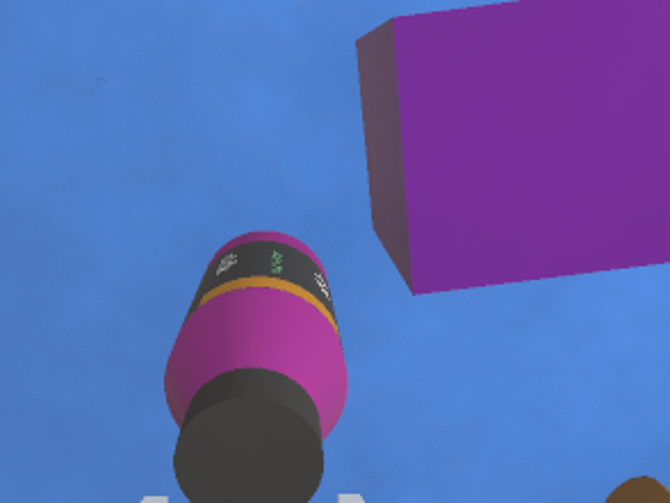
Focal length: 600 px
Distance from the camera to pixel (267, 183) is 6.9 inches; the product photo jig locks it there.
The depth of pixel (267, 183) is 6.9 inches.
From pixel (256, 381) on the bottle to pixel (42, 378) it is 4.6 inches.
